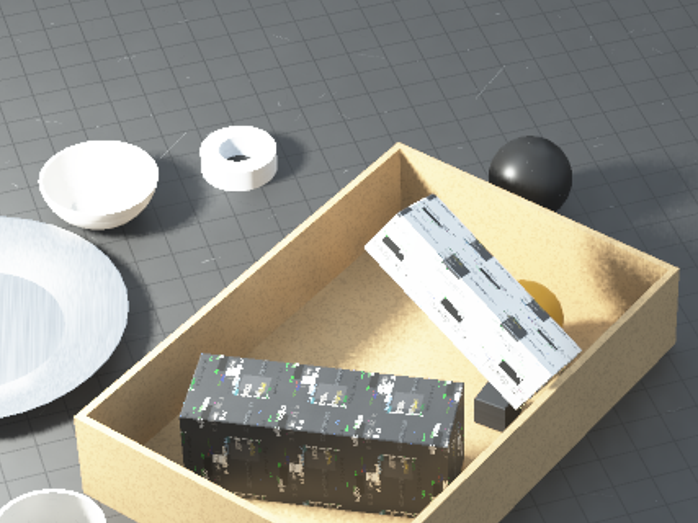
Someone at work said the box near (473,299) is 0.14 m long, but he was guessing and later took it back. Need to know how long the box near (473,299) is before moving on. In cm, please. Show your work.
Distance from the camera: about 213.3 cm
Endpoints: (395, 215), (550, 381)
Apparent span = sqrt((550 - 395)^2 + (381 - 215)^2) = 227 px
Focal length: about 3010 px
True span = distance from the camera * apparent span / focal length = 213.3 * 227 / 3010 = 16.1 cm
